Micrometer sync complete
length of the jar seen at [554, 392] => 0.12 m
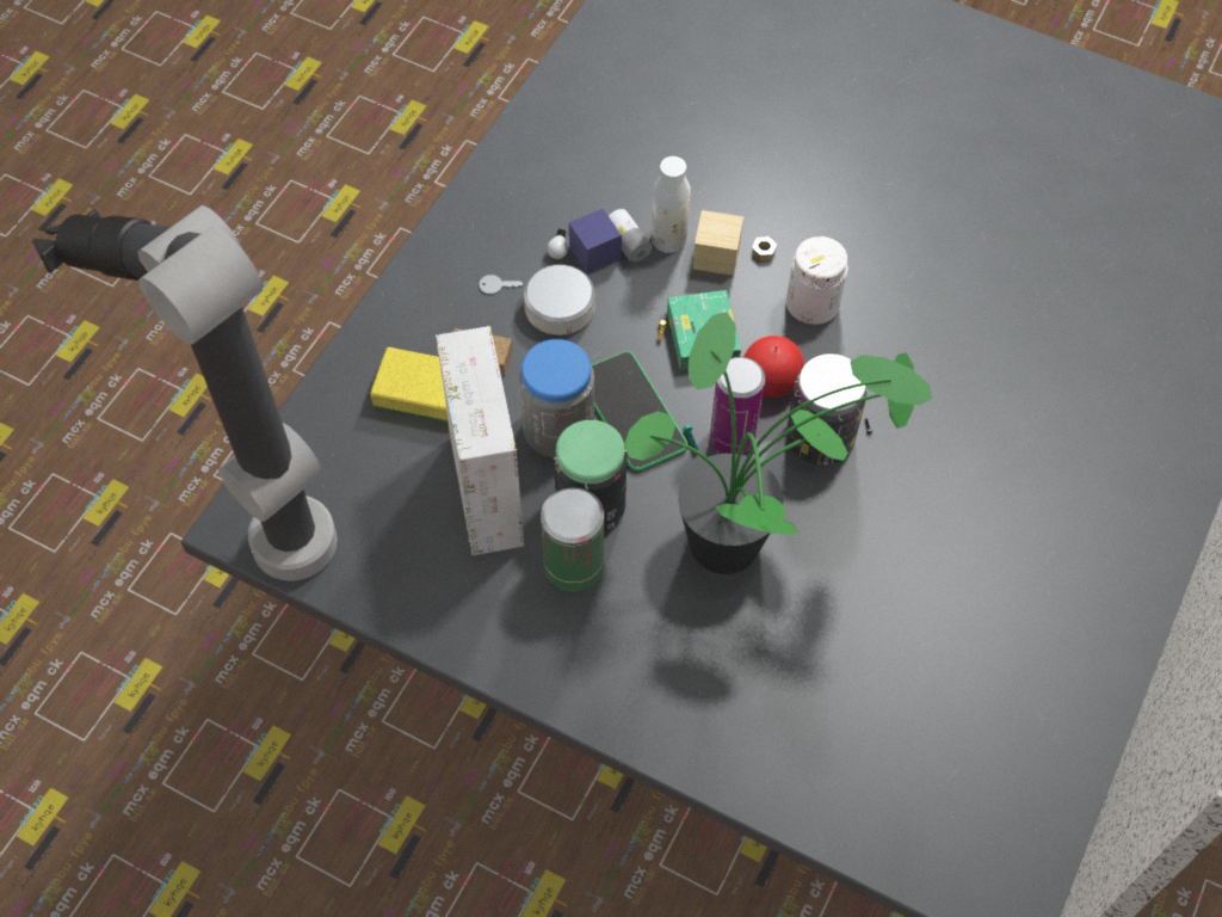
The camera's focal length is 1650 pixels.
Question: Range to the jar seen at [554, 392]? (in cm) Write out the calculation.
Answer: Physical size = 12.0 cm (from the question)
Opposite edges: (556, 339), (556, 444)
Apparent size = 444 - 339 = 105 px
Depth = focal length * physical size / apparent size = 1650 * 12.0 / 105 = 188.6 cm
